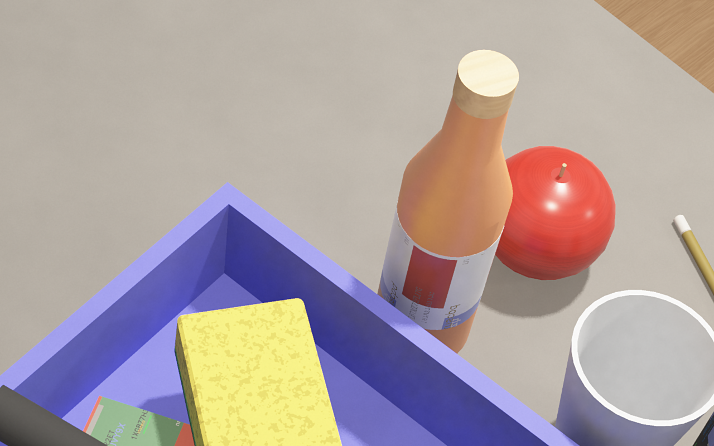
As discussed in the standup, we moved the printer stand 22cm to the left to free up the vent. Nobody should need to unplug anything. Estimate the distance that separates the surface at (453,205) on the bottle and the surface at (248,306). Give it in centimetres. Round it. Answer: 13cm
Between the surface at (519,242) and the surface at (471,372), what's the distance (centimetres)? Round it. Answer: 11cm
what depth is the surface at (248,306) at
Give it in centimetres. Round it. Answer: 83cm
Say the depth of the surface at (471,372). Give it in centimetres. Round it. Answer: 82cm
